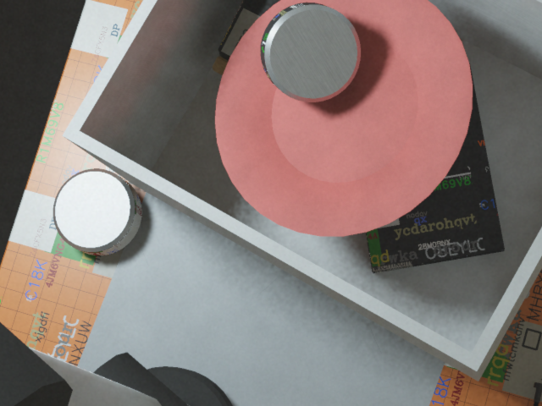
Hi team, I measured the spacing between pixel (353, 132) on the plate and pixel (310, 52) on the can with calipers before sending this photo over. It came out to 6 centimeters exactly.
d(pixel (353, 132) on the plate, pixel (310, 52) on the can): 6 centimeters
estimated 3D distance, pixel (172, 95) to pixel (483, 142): 22 centimeters
